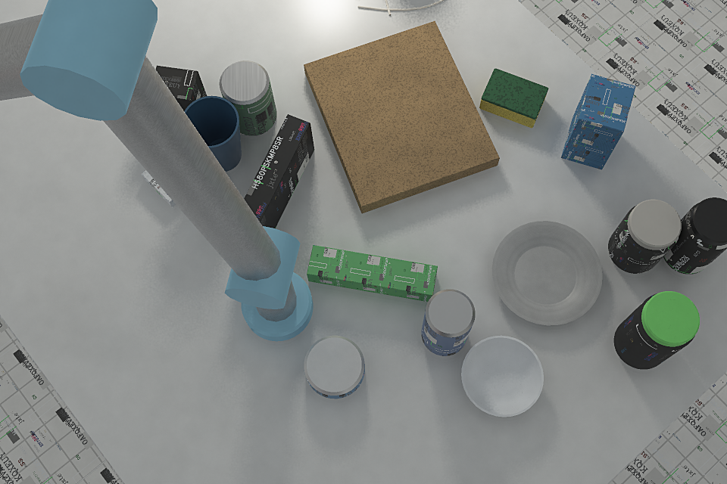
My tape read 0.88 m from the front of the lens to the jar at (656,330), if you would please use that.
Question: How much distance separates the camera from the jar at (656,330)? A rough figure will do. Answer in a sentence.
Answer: It's 0.88 m away.

